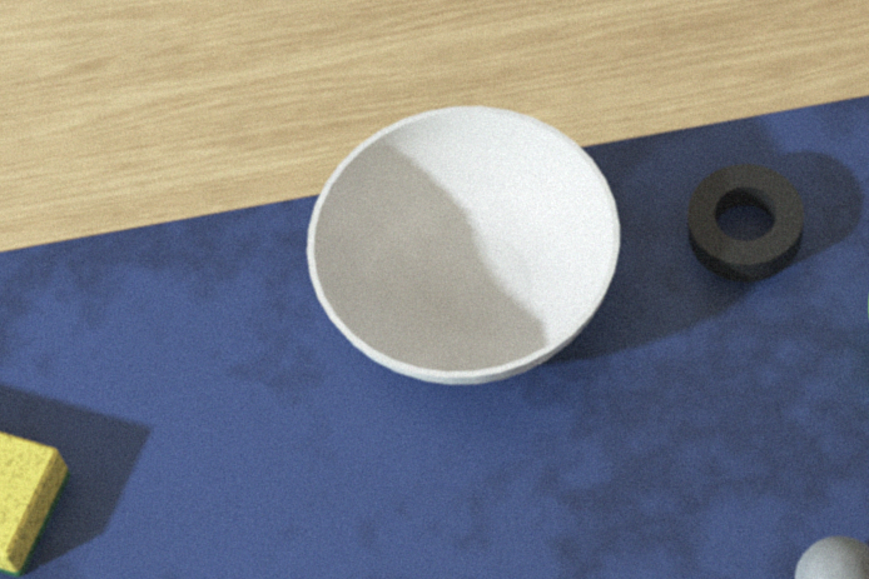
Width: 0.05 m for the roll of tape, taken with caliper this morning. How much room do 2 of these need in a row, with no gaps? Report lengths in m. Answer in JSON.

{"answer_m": 0.1}

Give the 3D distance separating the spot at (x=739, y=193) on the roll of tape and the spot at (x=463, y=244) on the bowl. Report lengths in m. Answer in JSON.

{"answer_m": 0.12}

